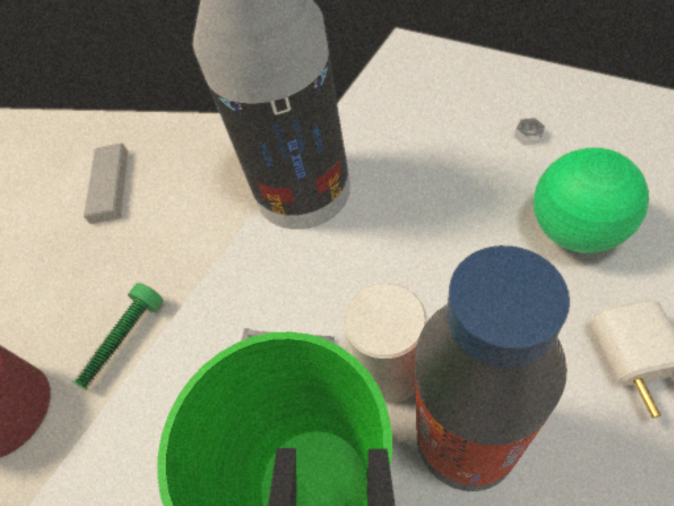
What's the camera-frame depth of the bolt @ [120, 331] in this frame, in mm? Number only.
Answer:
302
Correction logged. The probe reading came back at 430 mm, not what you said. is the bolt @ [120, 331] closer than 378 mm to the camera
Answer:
no
